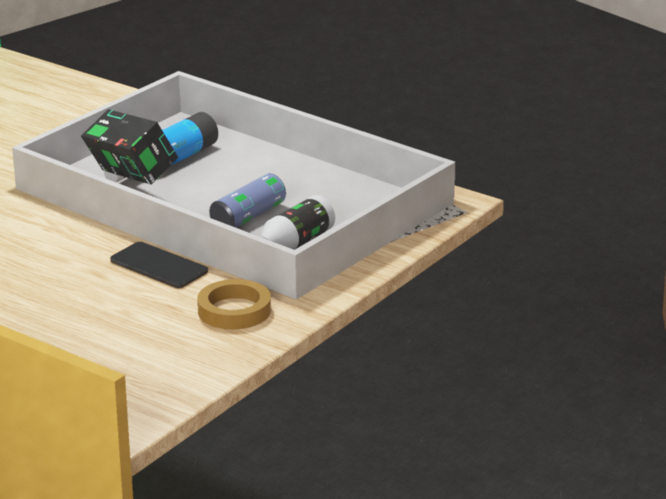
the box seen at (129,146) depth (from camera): 3.17 m.
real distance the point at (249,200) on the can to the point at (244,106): 0.34 m.
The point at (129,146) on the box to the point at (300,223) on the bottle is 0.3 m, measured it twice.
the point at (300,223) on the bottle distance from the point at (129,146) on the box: 0.3 m.
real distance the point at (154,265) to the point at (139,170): 0.19 m.
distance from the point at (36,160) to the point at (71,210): 0.1 m.
